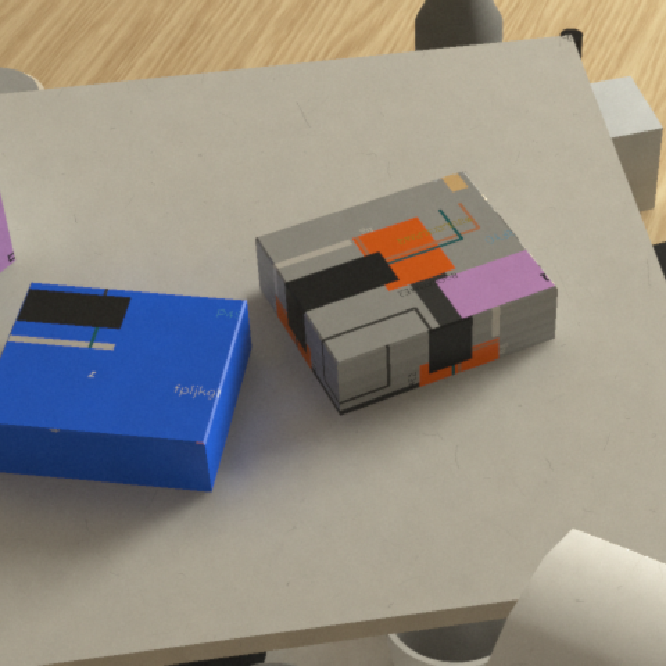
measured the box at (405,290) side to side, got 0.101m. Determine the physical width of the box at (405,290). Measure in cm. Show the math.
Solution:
Real size = 10.1 cm (your figure)
Answer: 10.1 cm
